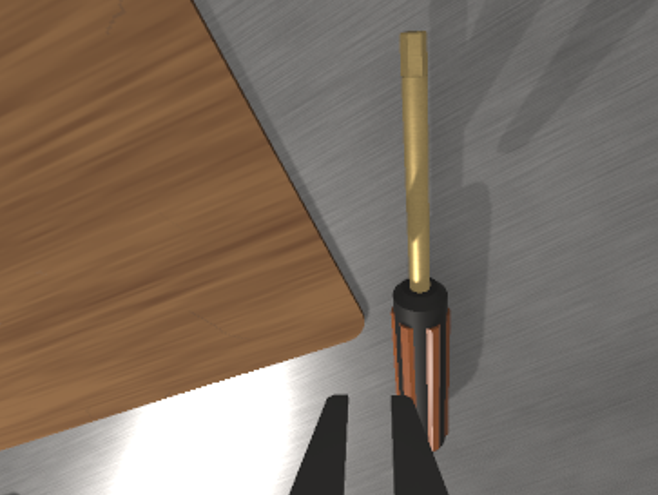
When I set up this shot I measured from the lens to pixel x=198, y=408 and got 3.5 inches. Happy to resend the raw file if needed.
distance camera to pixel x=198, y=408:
3.5 inches.
